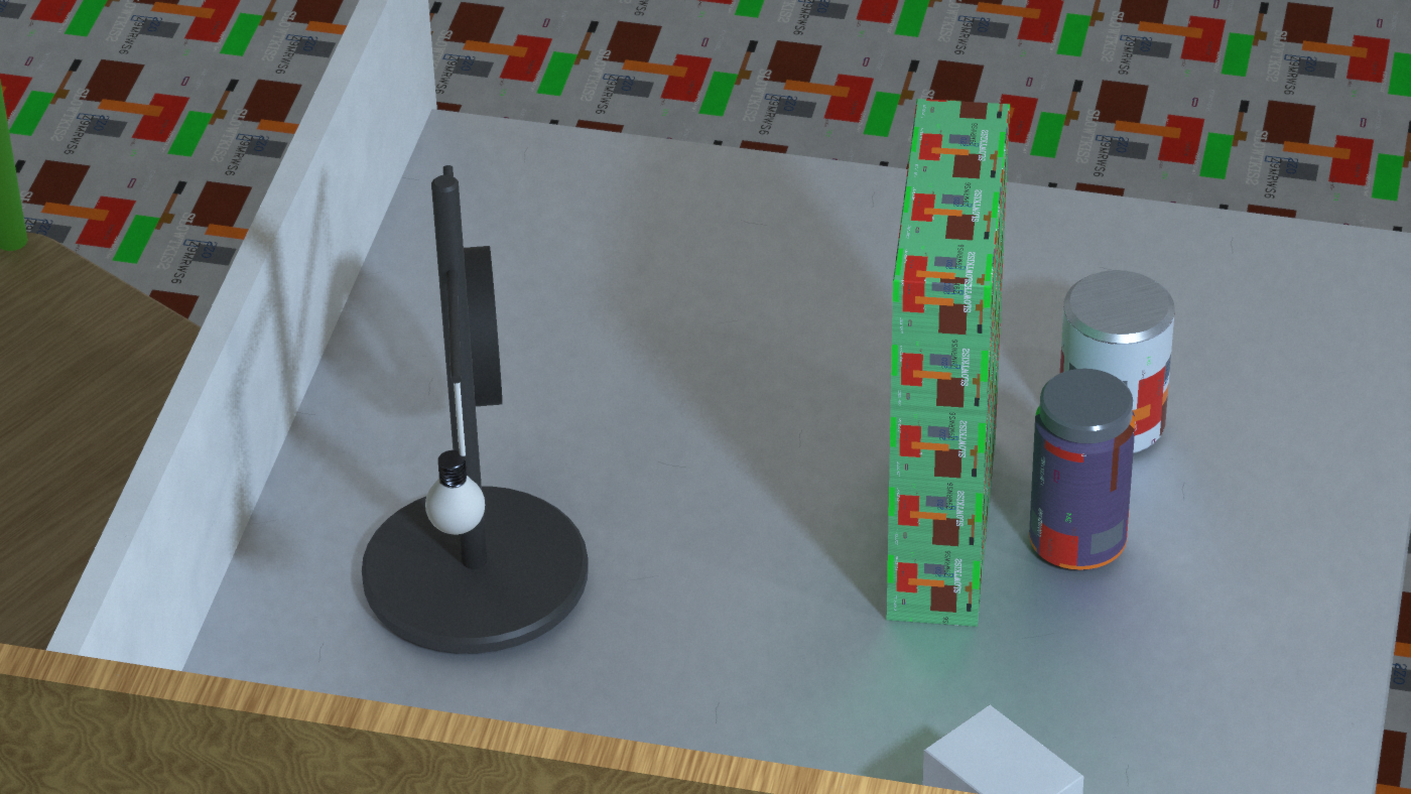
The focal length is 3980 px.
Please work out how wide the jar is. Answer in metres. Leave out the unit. 0.06
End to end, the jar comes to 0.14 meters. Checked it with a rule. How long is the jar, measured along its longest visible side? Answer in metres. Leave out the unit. 0.14
